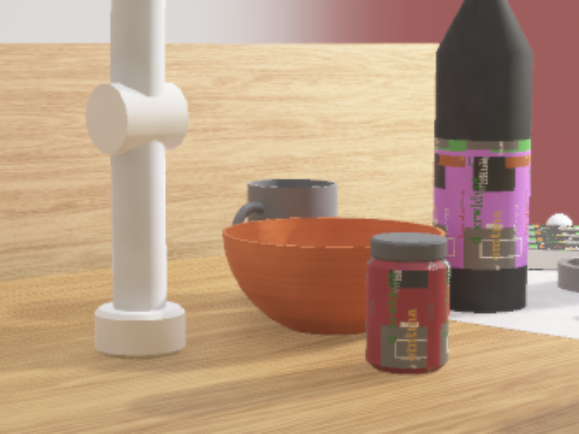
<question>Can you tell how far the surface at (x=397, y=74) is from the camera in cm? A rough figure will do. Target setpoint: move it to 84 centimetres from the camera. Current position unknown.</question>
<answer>189 centimetres</answer>
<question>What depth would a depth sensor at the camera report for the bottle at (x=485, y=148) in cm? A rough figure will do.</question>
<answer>129 centimetres</answer>
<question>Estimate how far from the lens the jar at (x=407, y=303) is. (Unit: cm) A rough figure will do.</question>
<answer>106 centimetres</answer>
